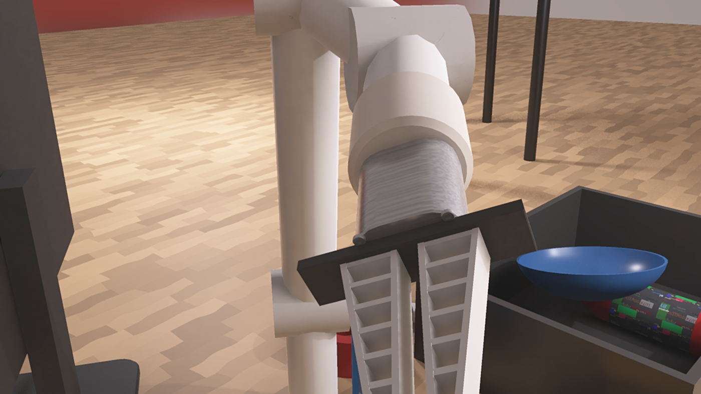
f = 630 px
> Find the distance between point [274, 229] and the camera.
Its depth is about 113.7 cm.
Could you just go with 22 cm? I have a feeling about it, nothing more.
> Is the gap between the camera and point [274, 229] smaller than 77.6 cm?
No
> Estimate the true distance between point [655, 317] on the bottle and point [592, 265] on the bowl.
The distance is about 10.6 cm.
